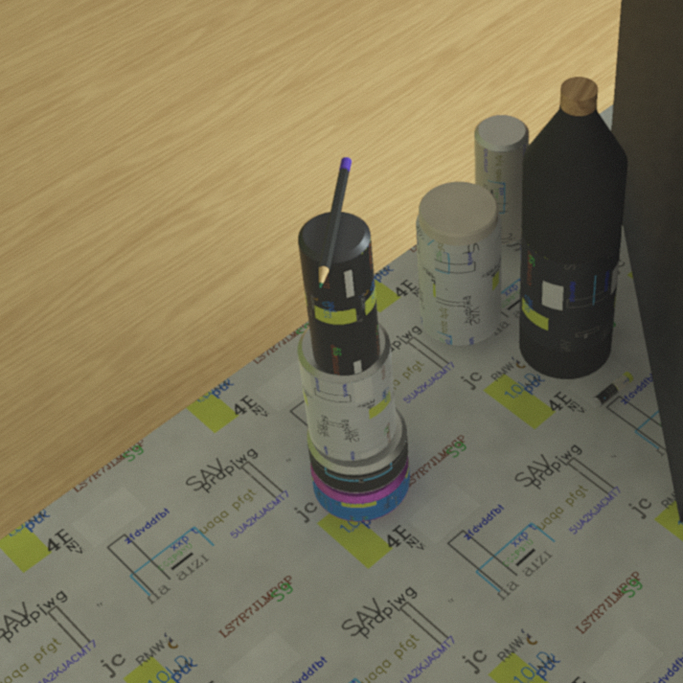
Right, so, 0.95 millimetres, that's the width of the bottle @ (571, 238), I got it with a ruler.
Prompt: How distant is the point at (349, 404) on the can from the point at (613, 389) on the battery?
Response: 294 millimetres.

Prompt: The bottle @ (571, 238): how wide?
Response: 0.95 millimetres can't be right. It looks like about 86 millimetres.

